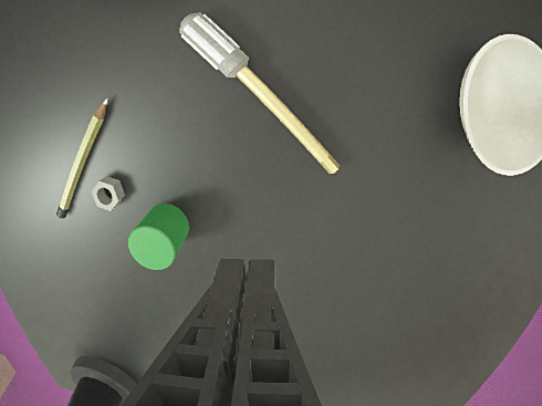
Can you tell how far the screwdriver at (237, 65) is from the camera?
142 mm.
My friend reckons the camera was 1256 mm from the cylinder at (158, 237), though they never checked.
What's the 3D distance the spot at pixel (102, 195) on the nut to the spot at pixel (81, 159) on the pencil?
29 mm.
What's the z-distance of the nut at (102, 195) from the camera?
186 mm.
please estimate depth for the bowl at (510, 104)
149 mm.
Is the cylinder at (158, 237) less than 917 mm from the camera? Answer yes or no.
Yes.
